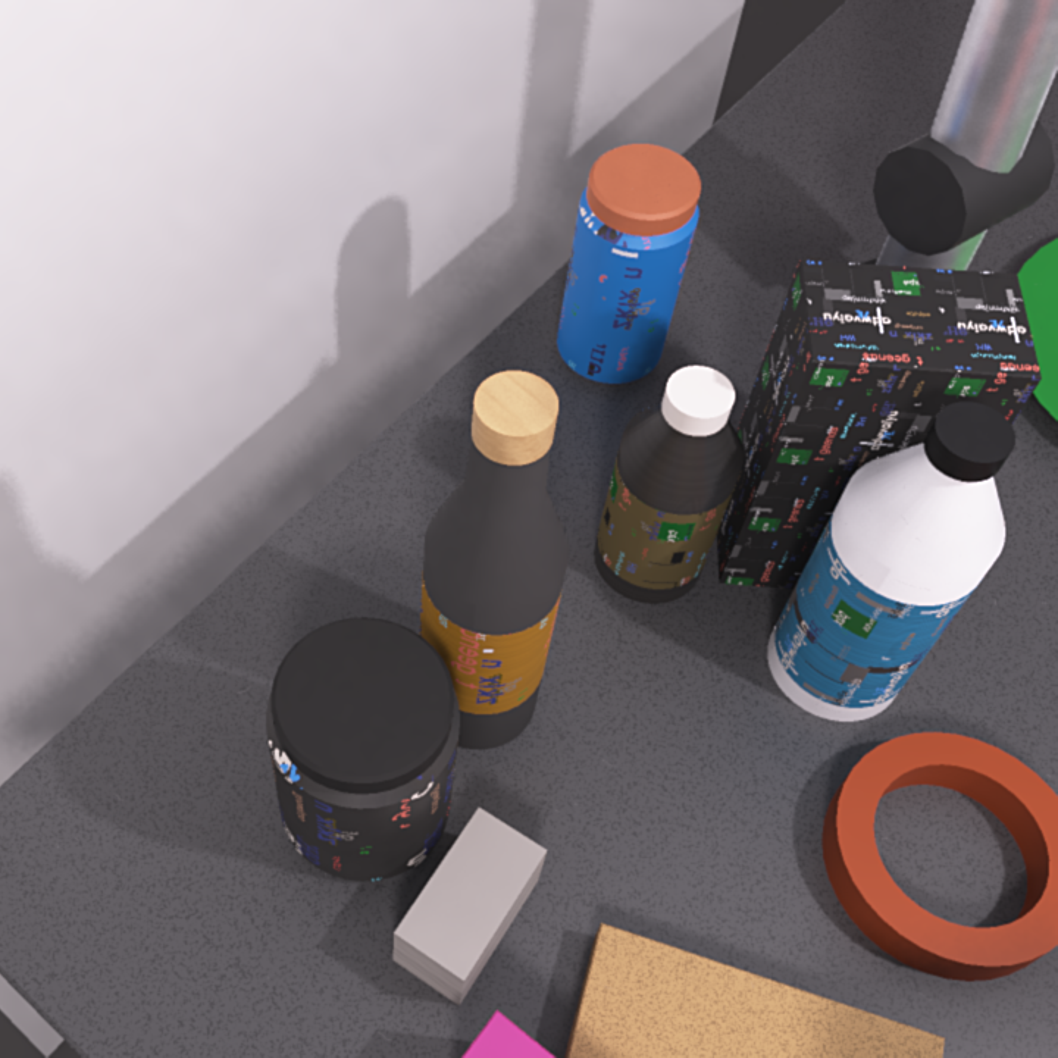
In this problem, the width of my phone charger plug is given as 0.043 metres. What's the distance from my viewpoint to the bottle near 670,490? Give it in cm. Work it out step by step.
True size ≈ 5.6 cm
Edge pixels: (614, 465), (728, 503)
Apparent size = √((728 - 614)² + (503 - 465)²) = 120 px
Focal length ≈ 1310 px
Distance from the camera = focal length × true size / apparent size = 1310 × 5.6 / 120 = 61.1 cm
